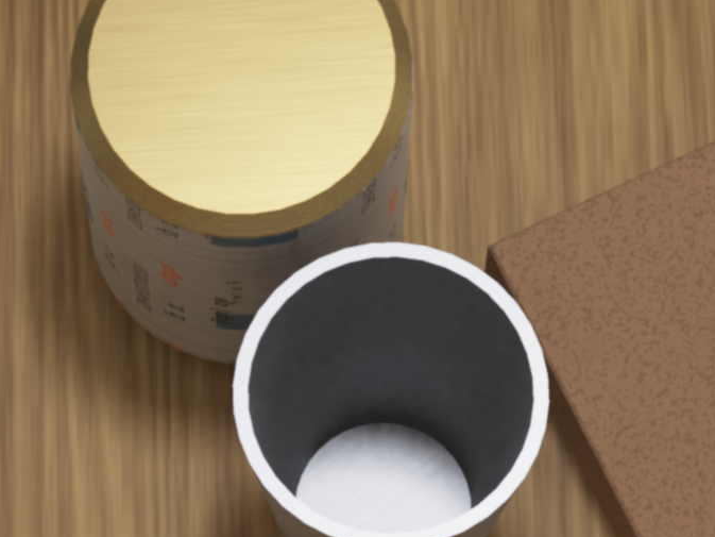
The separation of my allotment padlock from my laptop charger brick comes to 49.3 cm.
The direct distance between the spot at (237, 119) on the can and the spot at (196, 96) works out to 1 cm.
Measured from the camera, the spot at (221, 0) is 104.6 cm away.
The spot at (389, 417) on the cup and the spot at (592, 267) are 5.9 cm apart.
